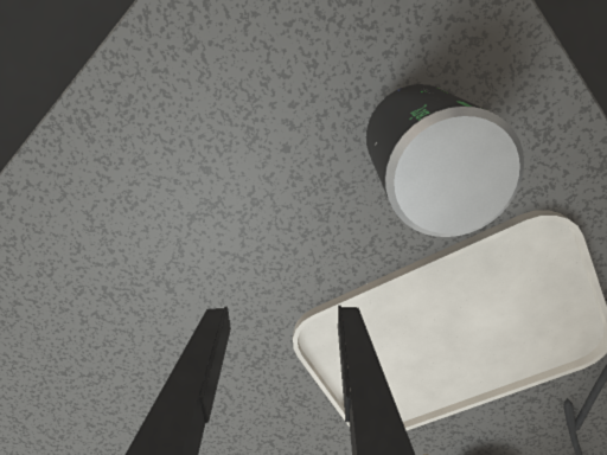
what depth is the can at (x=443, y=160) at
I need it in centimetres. 21.9 centimeters
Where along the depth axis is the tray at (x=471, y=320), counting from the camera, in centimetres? 39.3 centimeters
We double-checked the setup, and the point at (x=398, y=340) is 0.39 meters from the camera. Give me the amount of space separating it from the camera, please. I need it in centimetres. 39 centimeters
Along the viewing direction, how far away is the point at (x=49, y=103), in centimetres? 104.9 centimeters
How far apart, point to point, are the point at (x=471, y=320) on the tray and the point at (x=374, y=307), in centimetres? 9 centimeters
